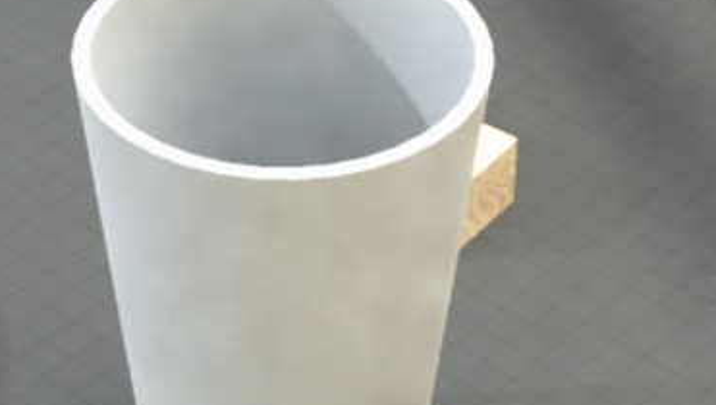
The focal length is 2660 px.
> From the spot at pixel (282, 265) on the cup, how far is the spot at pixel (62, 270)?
147 mm
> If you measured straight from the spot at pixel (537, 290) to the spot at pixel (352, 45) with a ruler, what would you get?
106 mm
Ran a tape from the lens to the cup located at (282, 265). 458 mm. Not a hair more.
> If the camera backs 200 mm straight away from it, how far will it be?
658 mm
